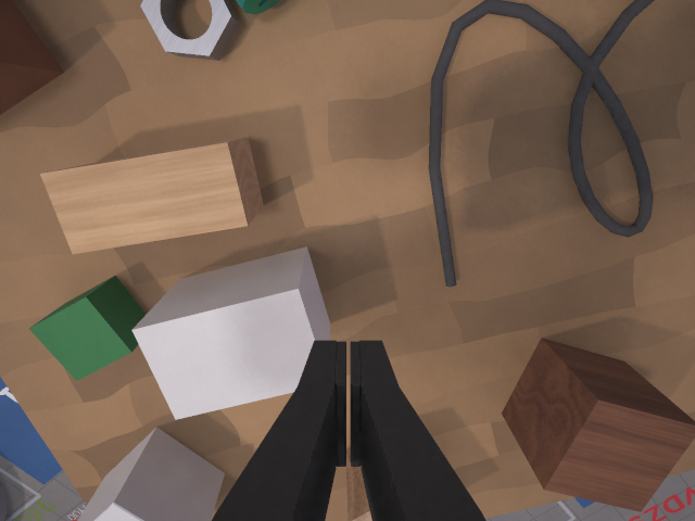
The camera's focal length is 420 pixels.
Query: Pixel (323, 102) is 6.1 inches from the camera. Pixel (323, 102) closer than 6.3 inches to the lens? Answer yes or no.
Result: yes
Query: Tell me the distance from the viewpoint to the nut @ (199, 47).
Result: The depth is 5.4 inches.
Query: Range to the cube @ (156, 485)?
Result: The camera is 7.1 inches from the cube @ (156, 485).
